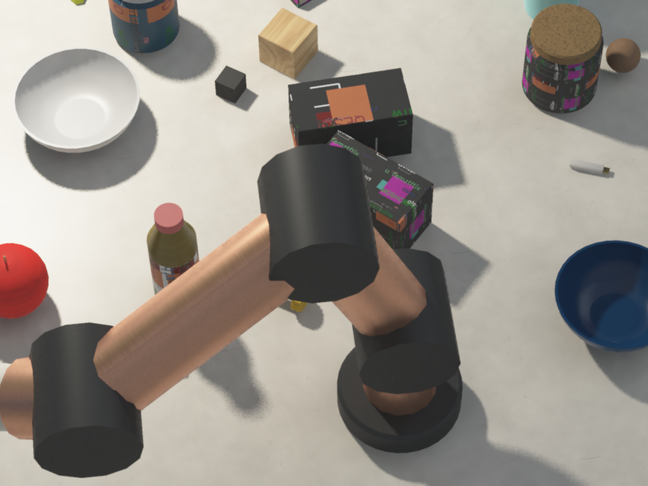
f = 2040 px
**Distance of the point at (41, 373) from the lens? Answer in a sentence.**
The distance from the camera to the point at (41, 373) is 1.83m.

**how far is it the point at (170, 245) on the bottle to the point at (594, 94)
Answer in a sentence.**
From the point at (170, 245) on the bottle to the point at (594, 94) it is 0.55m.

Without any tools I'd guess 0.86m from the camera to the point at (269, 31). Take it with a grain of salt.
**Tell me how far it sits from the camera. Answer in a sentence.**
The point at (269, 31) is at a depth of 2.33m.

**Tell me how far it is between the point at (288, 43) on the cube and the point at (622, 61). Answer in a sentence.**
The 3D distance between the point at (288, 43) on the cube and the point at (622, 61) comes to 0.38m.

